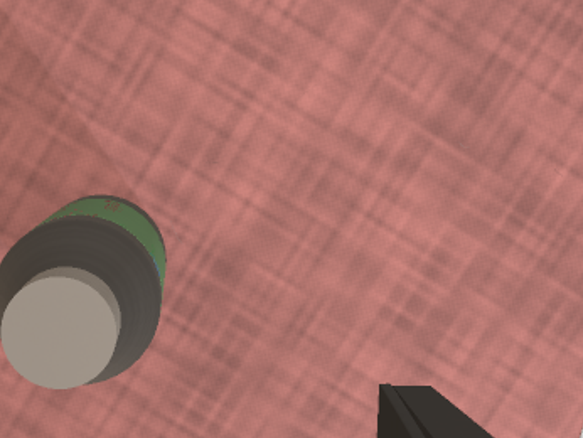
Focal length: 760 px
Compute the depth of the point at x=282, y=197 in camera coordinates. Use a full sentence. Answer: The camera is separated from the point at x=282, y=197 by 299 millimetres.
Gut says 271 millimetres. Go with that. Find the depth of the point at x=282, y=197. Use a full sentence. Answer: In camera coordinates, the point at x=282, y=197 has a depth of 299 millimetres.
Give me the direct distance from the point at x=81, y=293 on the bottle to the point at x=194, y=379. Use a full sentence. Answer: Taking depth into account, the point at x=81, y=293 on the bottle and the point at x=194, y=379 are 124 millimetres apart.
